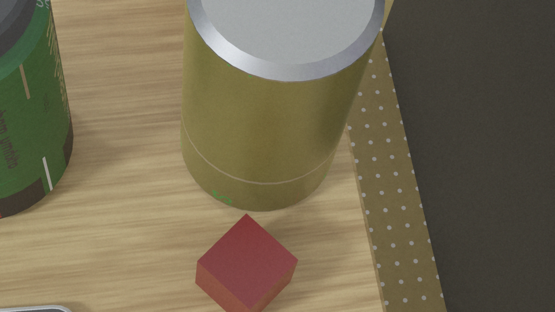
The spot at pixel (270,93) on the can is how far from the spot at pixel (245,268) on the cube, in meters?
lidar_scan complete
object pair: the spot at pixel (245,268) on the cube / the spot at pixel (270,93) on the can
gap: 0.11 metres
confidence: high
I get 0.11 metres.
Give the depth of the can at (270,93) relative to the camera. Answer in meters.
The depth is 0.428 metres.
